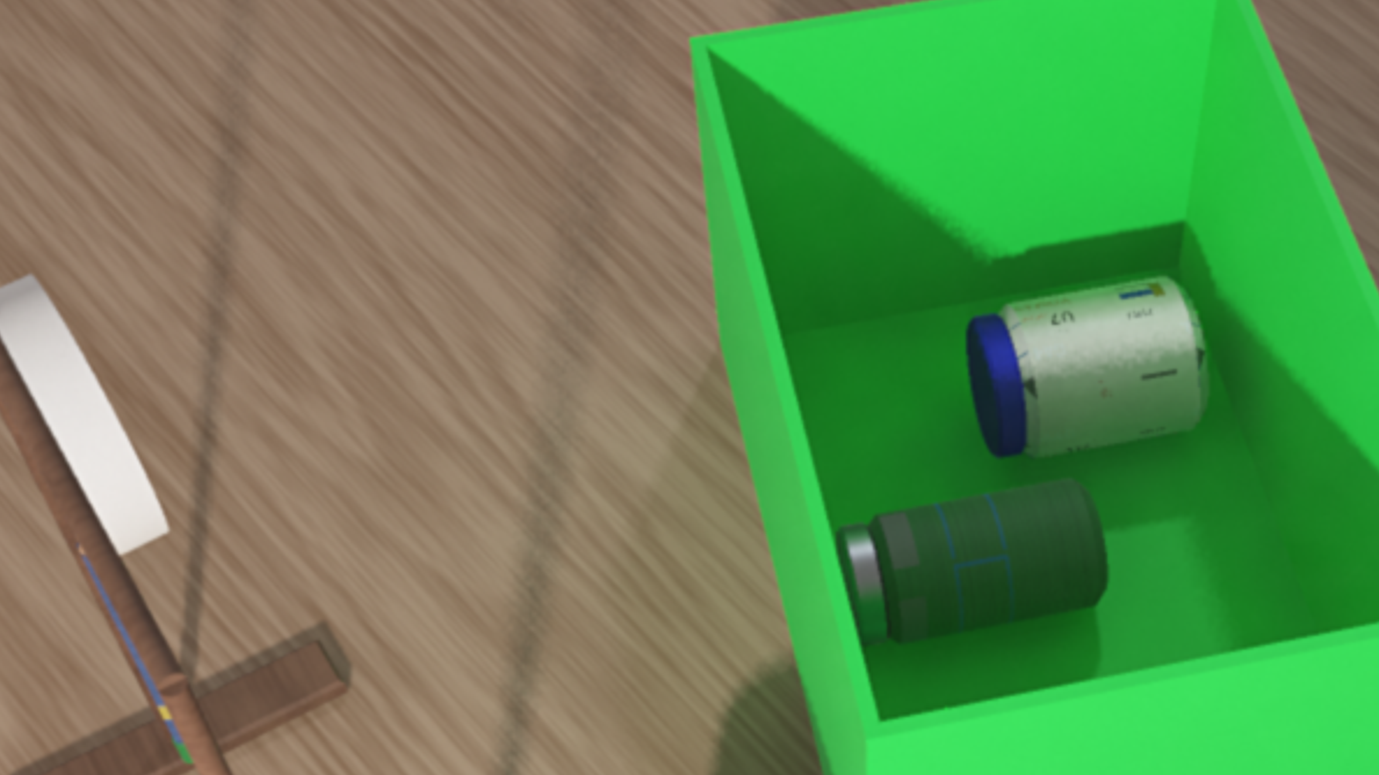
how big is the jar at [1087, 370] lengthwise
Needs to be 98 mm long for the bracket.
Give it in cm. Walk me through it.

Distance: about 121.2 cm
Edges: (971, 390), (1204, 348)
Apparent size = sqrt((1204 - 971)^2 + (390 - 348)^2) = 237 px
Focal length: about 2430 px
Real size = distance * apparent size / focal length = 121.2 * 237 / 2430 = 11.8 cm
